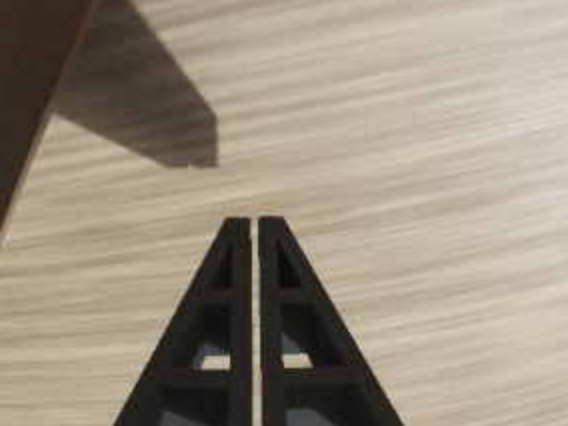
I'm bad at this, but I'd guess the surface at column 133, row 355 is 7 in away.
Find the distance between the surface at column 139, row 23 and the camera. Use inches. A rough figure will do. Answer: Approx. 3 in.
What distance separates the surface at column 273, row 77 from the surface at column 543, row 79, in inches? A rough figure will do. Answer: Approx. 2 in.
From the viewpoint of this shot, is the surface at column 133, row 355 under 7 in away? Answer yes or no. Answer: Yes.
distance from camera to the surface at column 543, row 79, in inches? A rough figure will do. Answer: Approx. 4 in.
